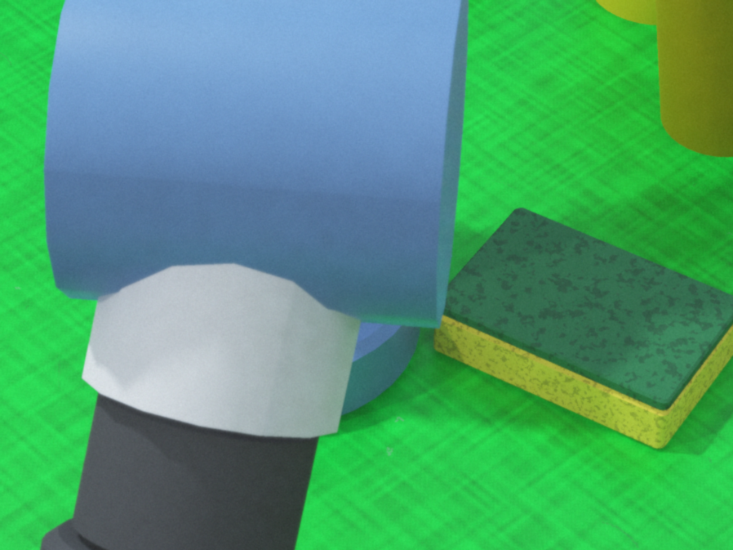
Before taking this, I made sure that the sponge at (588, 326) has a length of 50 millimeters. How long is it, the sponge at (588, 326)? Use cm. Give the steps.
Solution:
Actual size ≈ 5.0 cm (your figure)
Answer: 5.0 cm
